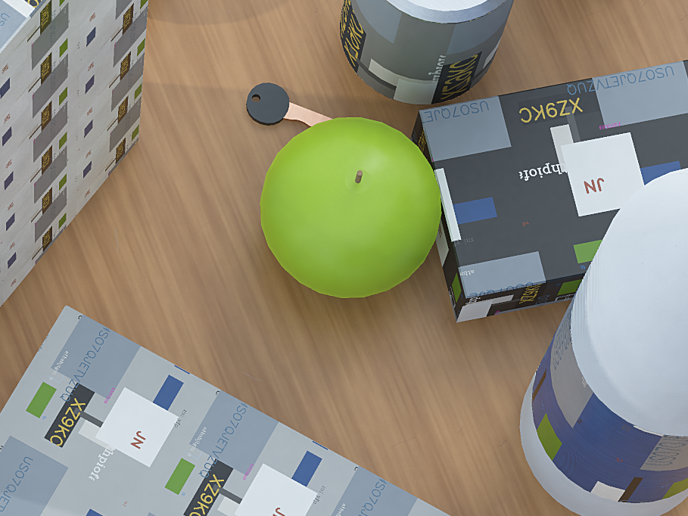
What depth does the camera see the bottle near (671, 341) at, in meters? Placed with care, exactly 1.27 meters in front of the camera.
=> 1.27
